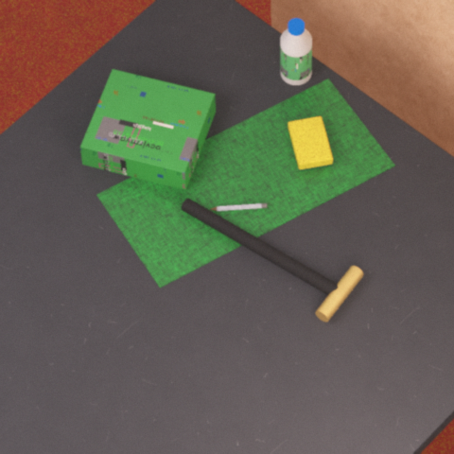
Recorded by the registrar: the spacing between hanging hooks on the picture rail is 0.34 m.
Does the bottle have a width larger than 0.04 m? Yes.
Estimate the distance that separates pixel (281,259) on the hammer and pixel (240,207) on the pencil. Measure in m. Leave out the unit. 0.14
